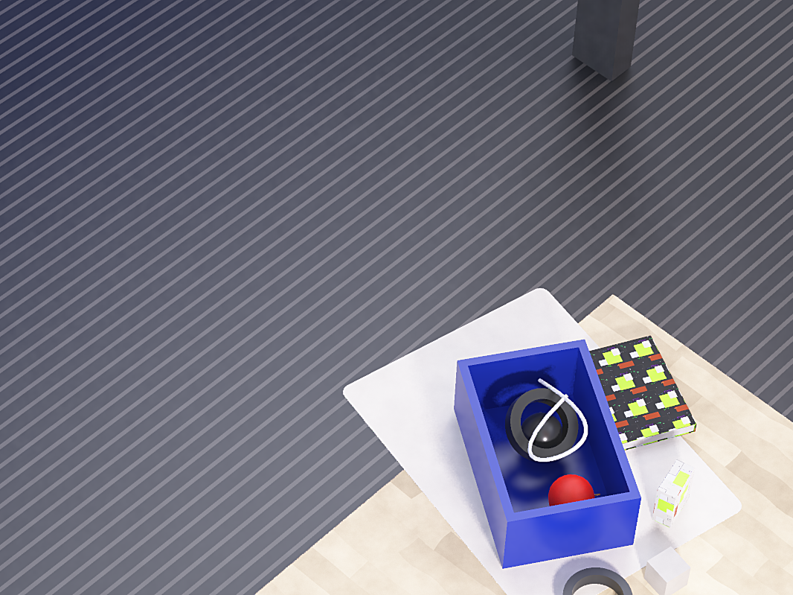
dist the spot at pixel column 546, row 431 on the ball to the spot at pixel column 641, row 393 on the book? Approximately 0.19m.
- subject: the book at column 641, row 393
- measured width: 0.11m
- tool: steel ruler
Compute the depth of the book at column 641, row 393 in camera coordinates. The depth is 3.56m.
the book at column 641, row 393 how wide 0.11m
